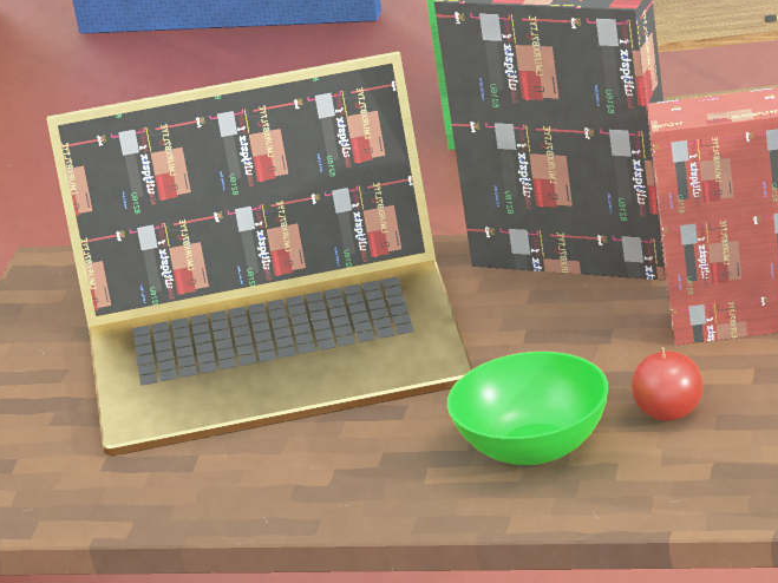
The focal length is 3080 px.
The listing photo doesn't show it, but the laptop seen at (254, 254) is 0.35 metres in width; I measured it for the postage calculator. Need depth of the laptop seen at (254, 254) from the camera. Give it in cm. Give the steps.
Physical span = 35.0 cm (from the question)
Endpoints: (80, 286), (428, 221)
Span in the image = √((428 - 80)² + (286 - 221)²) = 354 px
Distance = focal length · physical span / span in the image = 3080 · 35.0 / 354 = 304.5 cm
